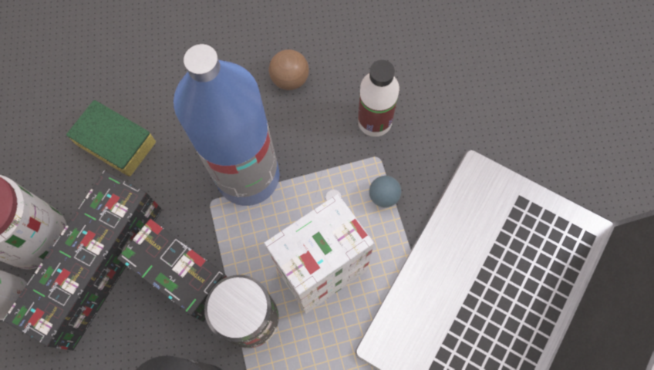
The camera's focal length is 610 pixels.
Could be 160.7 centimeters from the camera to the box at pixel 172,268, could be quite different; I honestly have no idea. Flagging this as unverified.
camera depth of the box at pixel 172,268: 72.5 centimeters.
